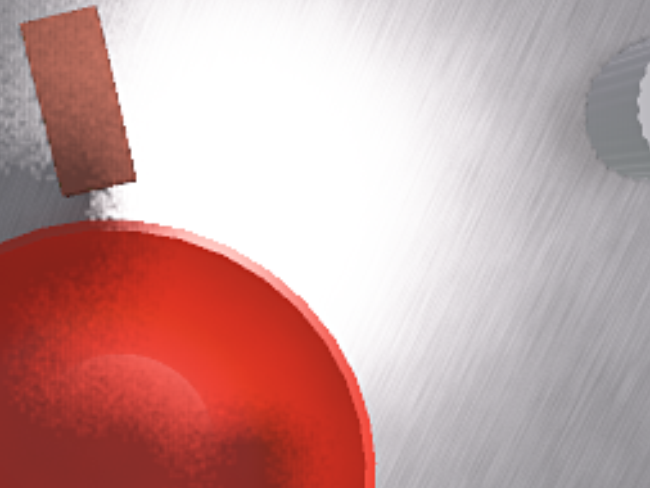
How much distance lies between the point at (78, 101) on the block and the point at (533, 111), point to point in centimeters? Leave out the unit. 15
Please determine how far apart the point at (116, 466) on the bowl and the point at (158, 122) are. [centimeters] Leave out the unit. 12
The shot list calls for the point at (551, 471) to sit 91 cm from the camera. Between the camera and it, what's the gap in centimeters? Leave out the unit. 29
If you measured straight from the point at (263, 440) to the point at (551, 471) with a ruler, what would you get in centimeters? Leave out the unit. 10
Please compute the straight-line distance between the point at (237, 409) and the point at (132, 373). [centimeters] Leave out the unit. 4
